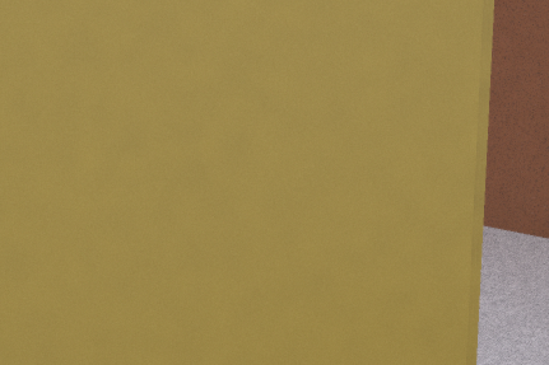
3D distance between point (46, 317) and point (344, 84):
187 millimetres.
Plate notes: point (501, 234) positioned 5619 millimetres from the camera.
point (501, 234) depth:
5619 millimetres.
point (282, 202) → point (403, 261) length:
80 millimetres.
